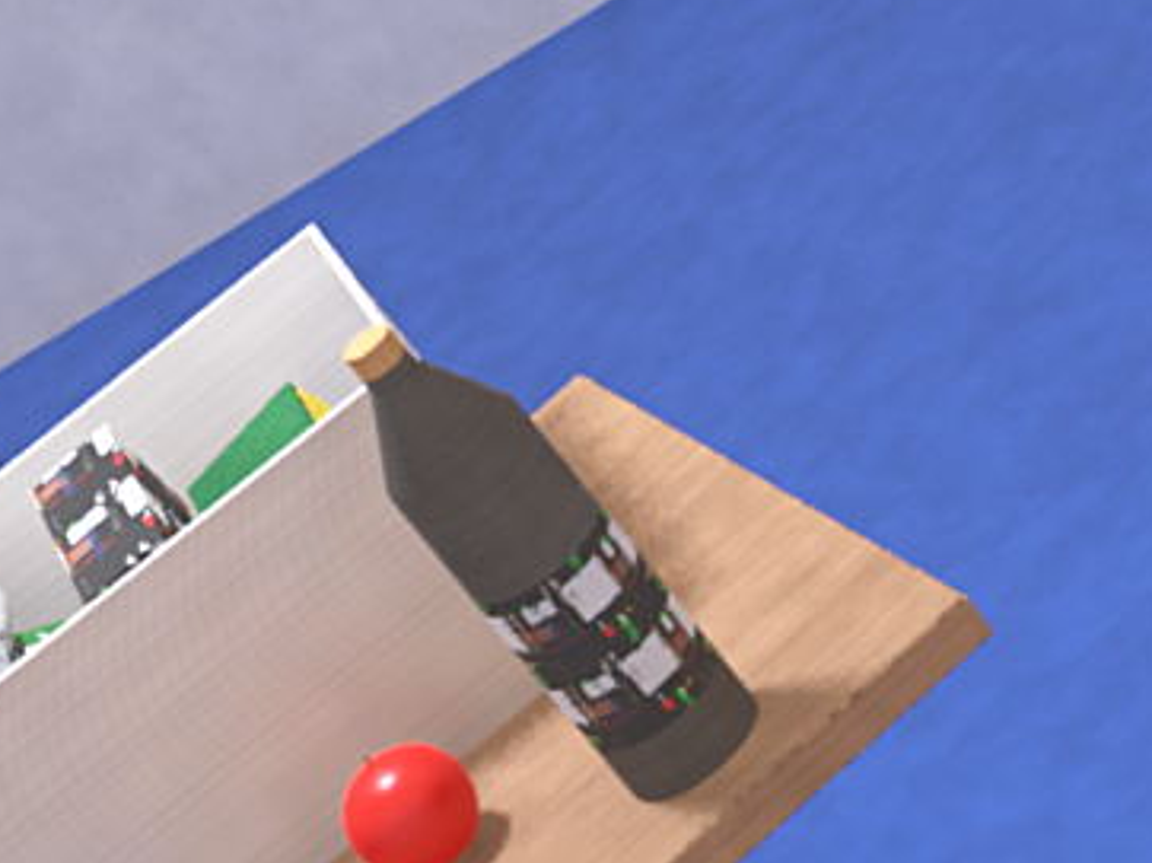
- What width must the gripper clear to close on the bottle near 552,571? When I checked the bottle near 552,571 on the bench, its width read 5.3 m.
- I think there's been a mix-up: it looks like 0.09 m, not 5.3 m.
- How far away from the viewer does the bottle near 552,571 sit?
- 2.99 m.
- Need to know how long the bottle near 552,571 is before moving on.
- I make the bottle near 552,571 about 0.32 m.
